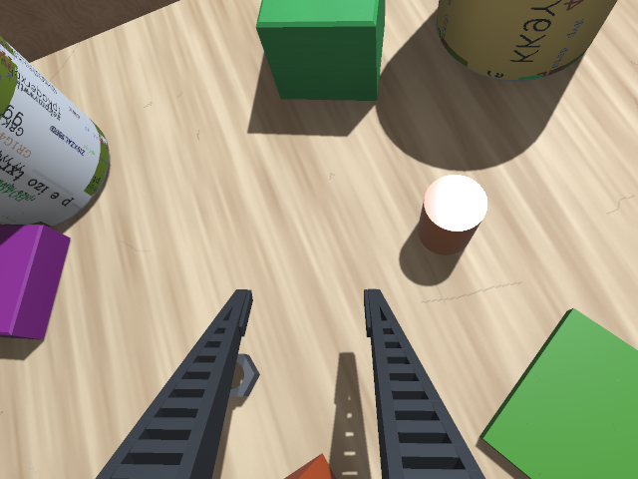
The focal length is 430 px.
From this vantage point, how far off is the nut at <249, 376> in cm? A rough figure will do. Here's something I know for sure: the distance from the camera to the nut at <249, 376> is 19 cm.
19 cm

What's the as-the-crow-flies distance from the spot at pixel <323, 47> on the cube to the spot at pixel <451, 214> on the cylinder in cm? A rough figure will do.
Roughly 10 cm

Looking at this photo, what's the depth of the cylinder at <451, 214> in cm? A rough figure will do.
Roughly 18 cm

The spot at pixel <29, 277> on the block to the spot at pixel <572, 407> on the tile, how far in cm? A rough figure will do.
Roughly 25 cm

